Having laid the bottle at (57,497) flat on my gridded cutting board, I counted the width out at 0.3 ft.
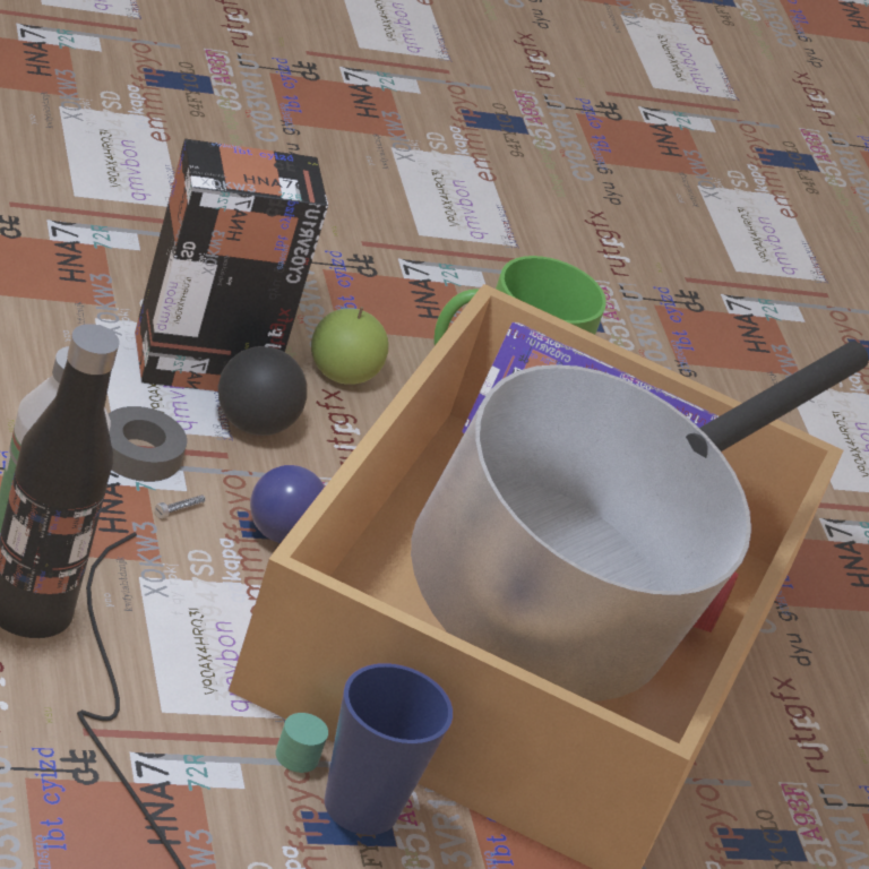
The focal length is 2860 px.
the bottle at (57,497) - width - 0.3 ft.
